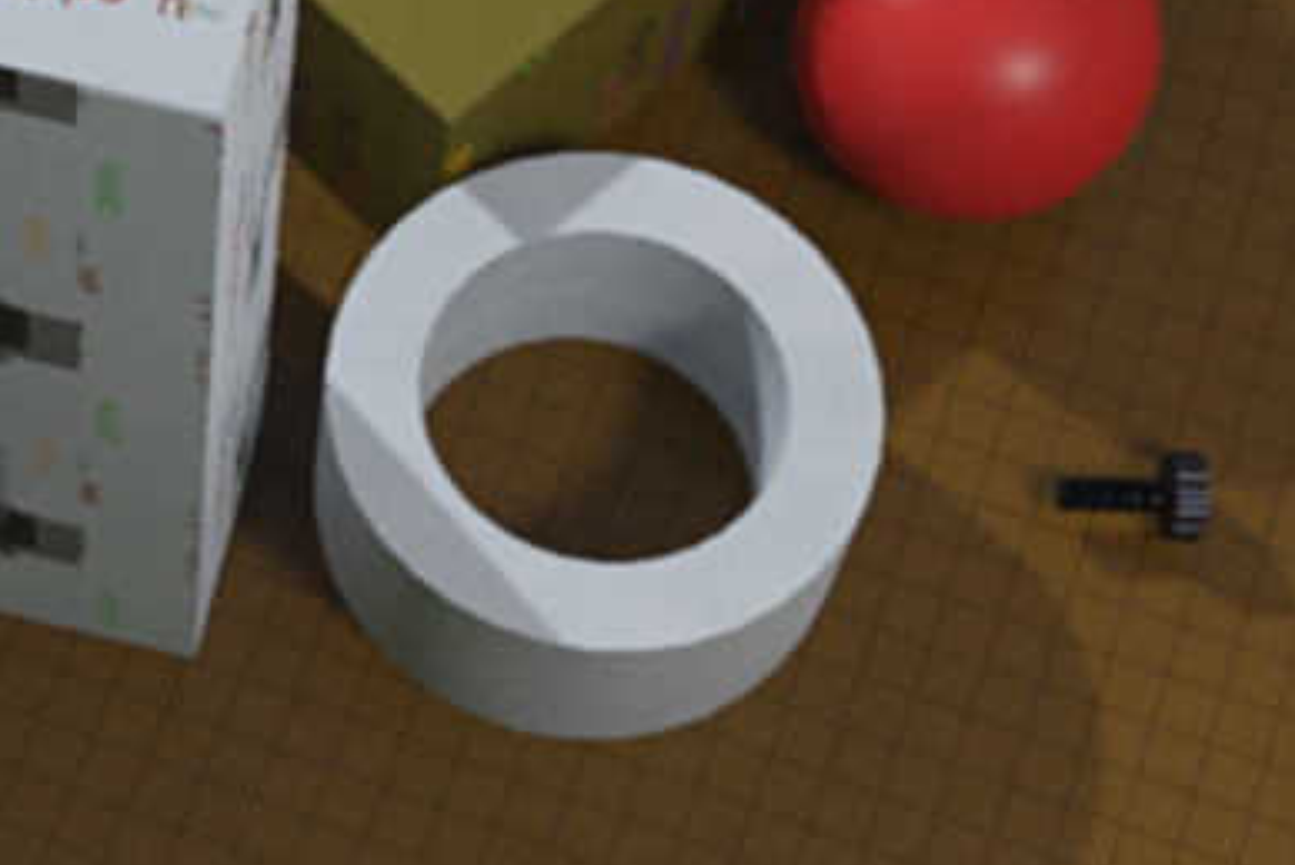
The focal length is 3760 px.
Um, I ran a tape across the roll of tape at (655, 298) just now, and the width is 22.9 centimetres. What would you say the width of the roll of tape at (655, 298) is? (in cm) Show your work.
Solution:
Actual size = 22.9 cm (your figure)
There's nothing to calculate: the width is 22.9 cm.
